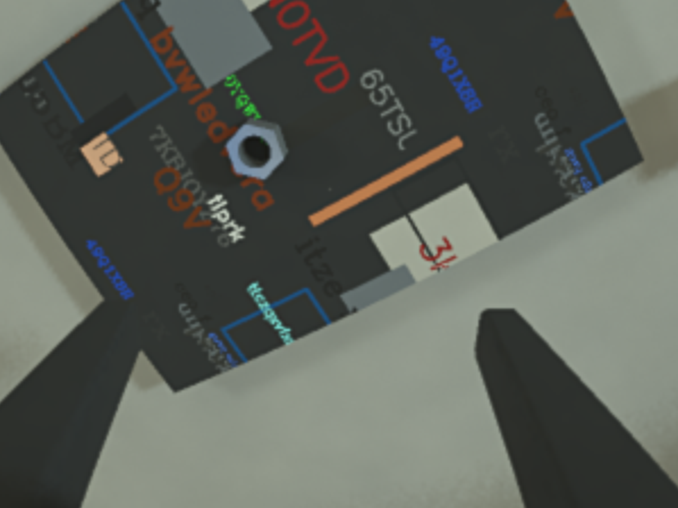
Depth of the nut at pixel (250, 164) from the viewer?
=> 21.2 cm.
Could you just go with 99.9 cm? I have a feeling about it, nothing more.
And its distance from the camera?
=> About 21.2 cm from the camera.
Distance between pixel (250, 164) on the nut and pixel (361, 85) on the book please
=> It comes to 4.3 cm.
